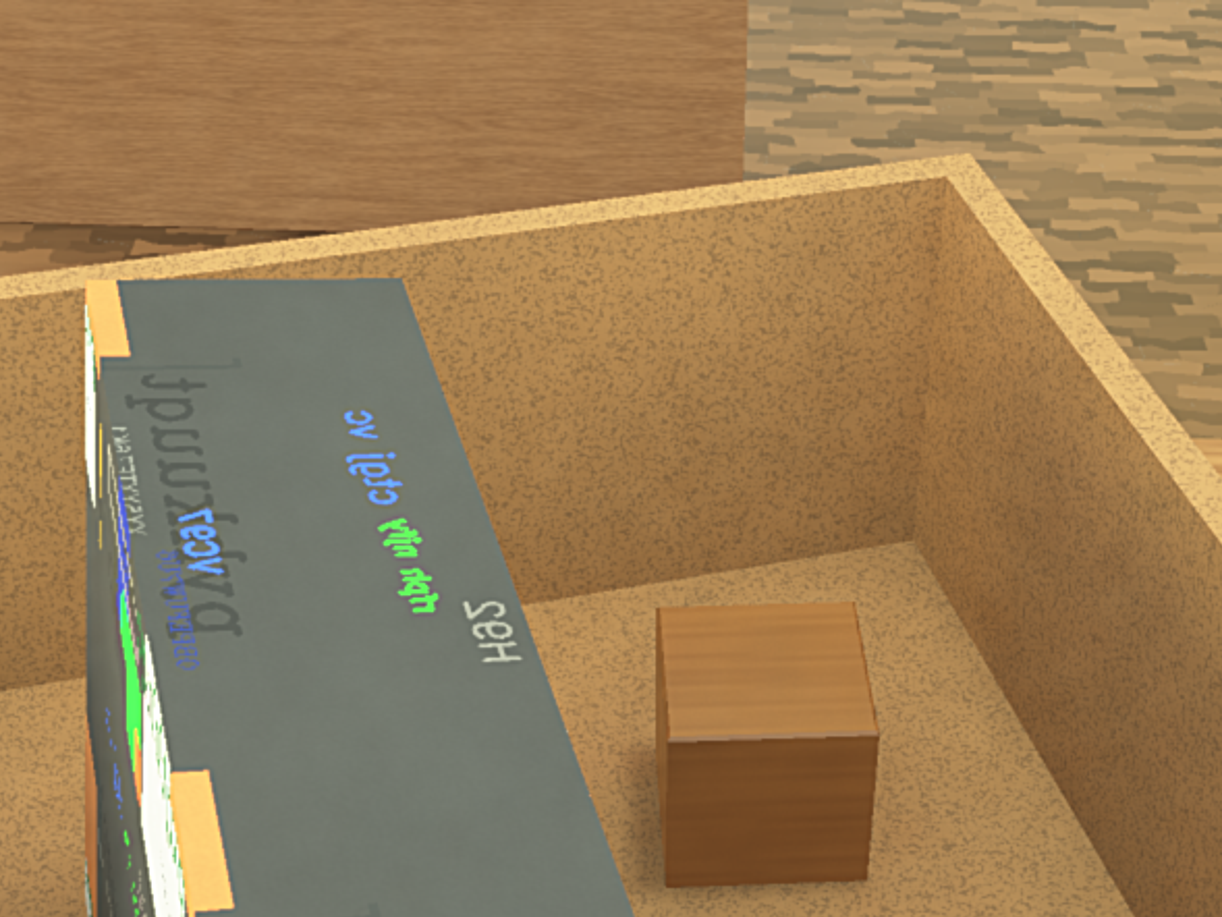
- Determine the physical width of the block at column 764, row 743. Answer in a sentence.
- Edge to edge, the block at column 764, row 743 spans 2 in.
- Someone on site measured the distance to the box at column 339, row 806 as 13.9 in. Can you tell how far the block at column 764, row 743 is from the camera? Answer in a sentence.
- The depth of the block at column 764, row 743 is 21.5 in.
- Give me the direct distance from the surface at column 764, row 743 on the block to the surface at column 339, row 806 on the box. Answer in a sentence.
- Measured in 3D, the distance from the surface at column 764, row 743 on the block to the surface at column 339, row 806 on the box is 8.1 in.
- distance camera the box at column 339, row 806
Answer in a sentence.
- The depth of the box at column 339, row 806 is 13.9 in.
